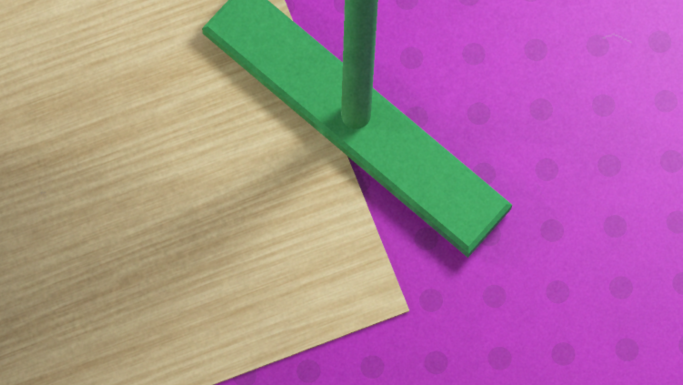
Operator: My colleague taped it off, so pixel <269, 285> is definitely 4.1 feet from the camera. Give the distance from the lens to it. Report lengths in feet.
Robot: It's 4.1 feet away.
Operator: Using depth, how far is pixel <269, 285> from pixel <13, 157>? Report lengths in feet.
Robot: 0.4 feet
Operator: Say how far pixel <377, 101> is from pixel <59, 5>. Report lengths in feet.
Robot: It comes to 0.4 feet.
